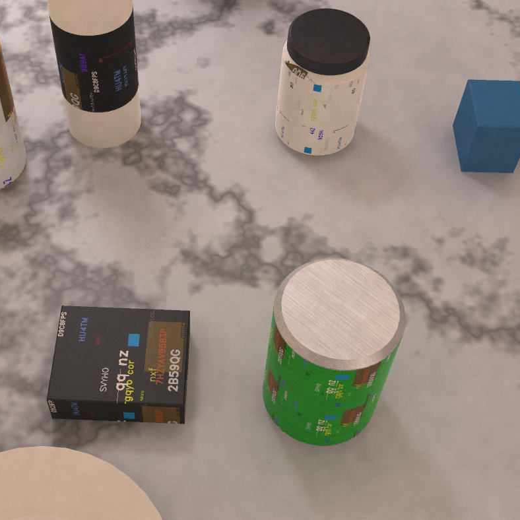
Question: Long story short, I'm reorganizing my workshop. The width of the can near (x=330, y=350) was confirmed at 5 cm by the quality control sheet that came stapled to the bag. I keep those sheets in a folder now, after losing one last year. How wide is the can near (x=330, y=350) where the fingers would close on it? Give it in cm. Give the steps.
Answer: Physical size ~ 5.0 cm (your figure)
No estimate is needed, so the answer is 5.0 cm.
